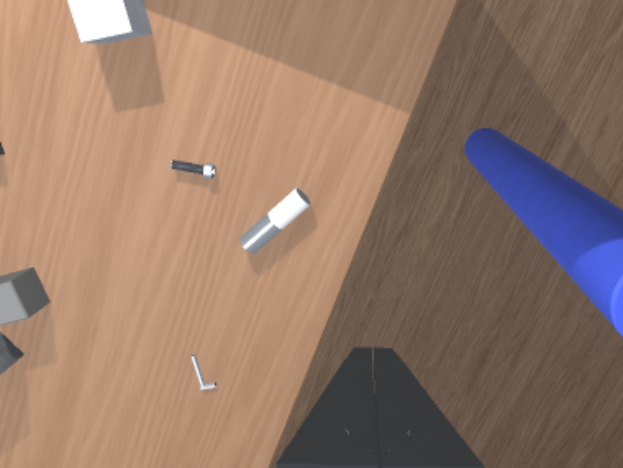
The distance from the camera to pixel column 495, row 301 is 1.322 meters.
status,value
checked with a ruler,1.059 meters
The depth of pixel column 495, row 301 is 1.059 meters.
